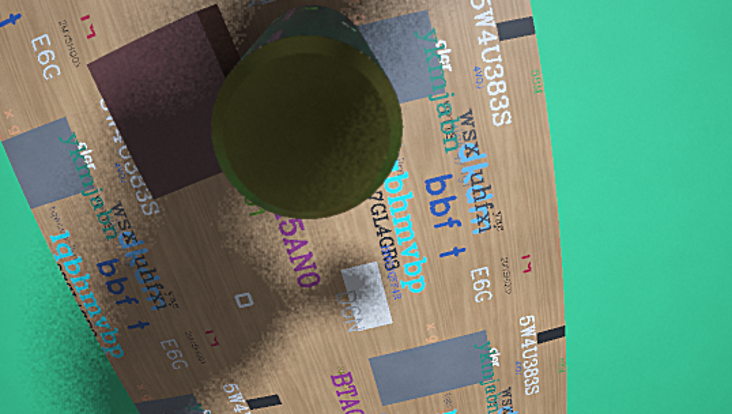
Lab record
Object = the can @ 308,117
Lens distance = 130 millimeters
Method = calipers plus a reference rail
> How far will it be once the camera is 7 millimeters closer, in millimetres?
123
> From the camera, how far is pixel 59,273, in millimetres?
269
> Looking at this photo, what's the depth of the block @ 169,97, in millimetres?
197
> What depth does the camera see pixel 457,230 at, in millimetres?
276
